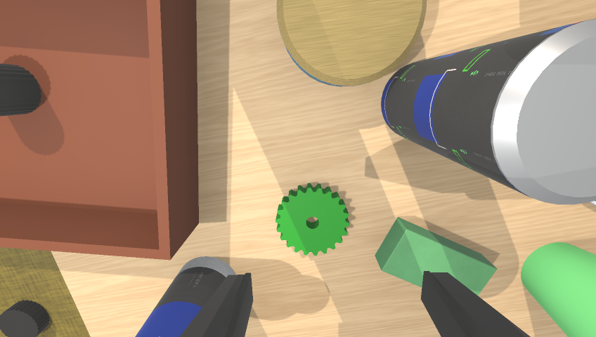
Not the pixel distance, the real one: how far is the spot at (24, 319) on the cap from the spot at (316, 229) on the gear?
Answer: approximately 262mm
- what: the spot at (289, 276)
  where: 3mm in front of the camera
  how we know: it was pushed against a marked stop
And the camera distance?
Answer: That 3mm doesn't fit this picture. I'd estimate 248mm.
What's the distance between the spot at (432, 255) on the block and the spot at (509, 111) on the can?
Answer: approximately 162mm
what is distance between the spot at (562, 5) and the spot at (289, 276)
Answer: approximately 273mm
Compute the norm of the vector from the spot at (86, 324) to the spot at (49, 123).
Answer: approximately 181mm
